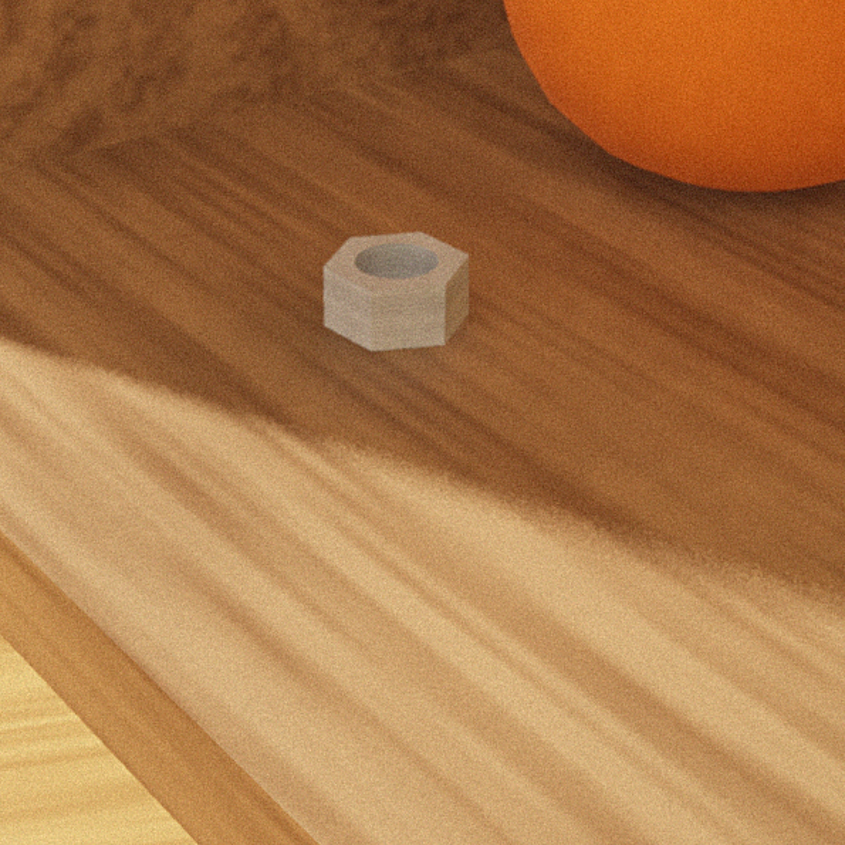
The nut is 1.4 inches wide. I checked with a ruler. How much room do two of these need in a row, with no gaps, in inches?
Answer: 2.8 inches.
